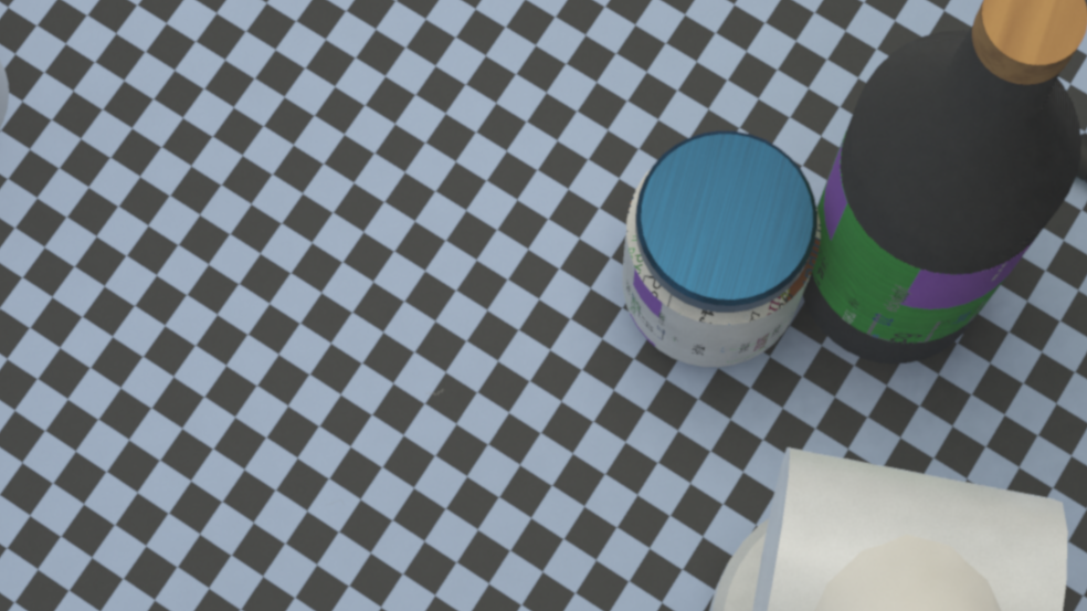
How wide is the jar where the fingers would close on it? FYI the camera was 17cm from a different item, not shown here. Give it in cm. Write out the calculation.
Depth ≈ 82.8 cm
Endpoints: (629, 212), (806, 283)
Span in pixels = sqrt((806 - 629)^2 + (283 - 212)^2) = 191 px
Focal length ≈ 2240 px
Actual span = depth * span in pixels / focal length = 82.8 * 191 / 2240 = 7.1 cm
